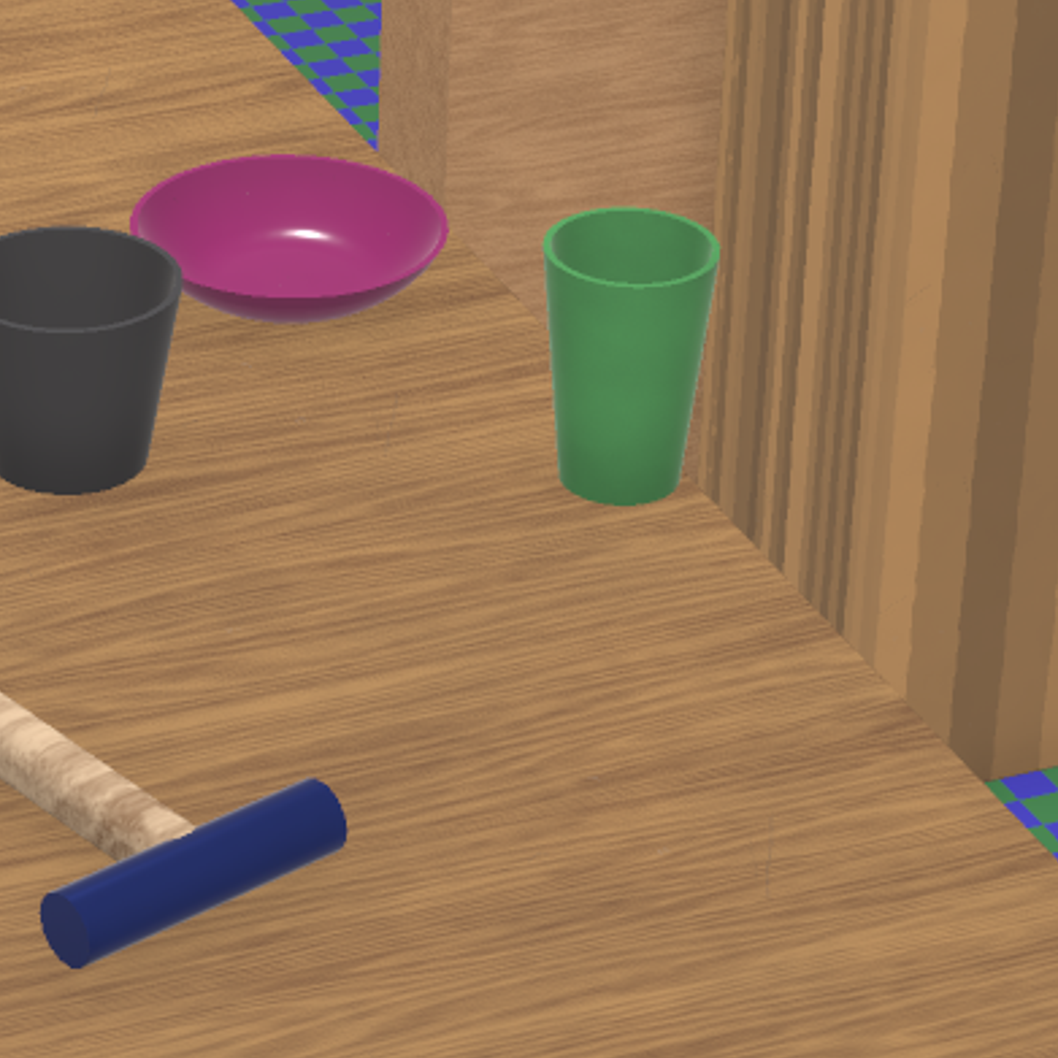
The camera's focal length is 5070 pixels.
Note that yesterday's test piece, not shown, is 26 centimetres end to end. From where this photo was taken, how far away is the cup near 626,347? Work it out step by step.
Actual size ≈ 11.2 cm
Opposite edges: (631, 209), (631, 504)
Size in pixels = 504 - 209 = 295 px
Depth = focal length × actual size / size in pixels = 5070 × 11.2 / 295 = 192.5 cm
